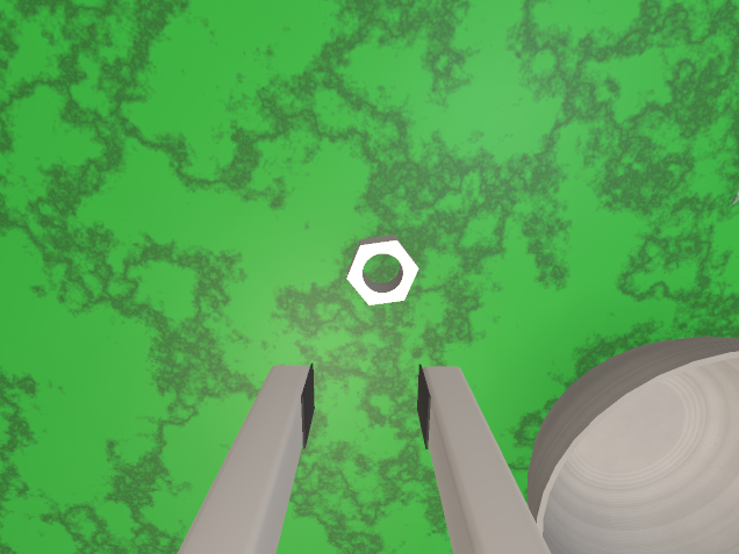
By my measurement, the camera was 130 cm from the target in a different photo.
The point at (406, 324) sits 21.9 cm from the camera.
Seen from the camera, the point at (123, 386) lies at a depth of 22.6 cm.
